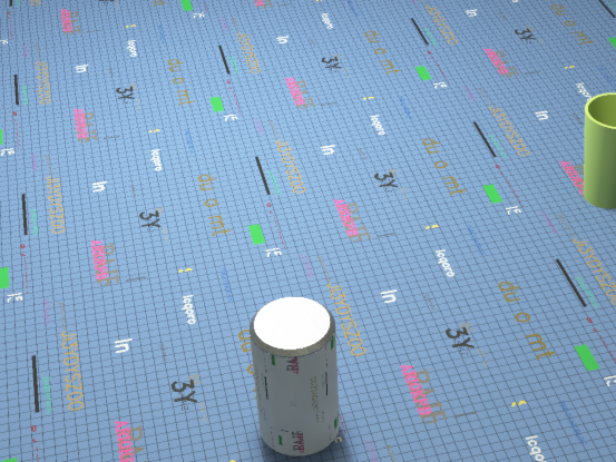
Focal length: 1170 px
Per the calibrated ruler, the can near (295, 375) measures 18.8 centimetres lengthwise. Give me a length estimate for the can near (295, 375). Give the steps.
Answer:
Actual span = 18.8 cm (your figure)
So the length is 18.8 cm.
